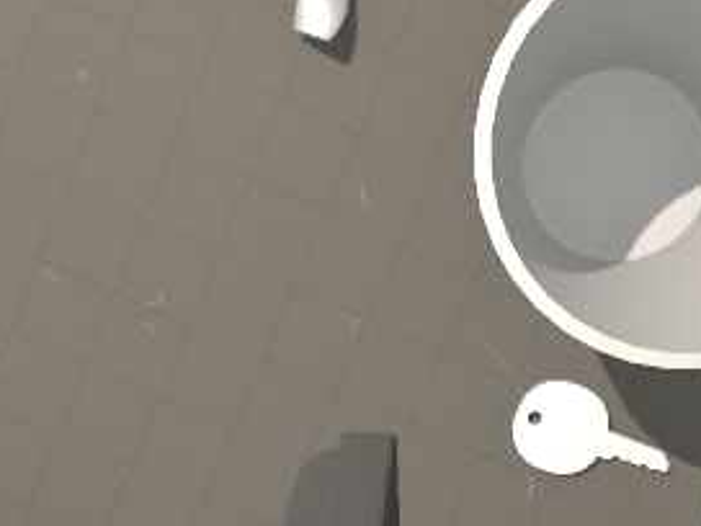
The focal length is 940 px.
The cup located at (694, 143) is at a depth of 241 mm.
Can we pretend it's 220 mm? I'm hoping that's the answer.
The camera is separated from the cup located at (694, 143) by 241 mm.
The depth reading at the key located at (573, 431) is 249 mm.
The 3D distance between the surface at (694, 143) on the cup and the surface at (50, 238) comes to 174 mm.
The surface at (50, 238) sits 264 mm from the camera.
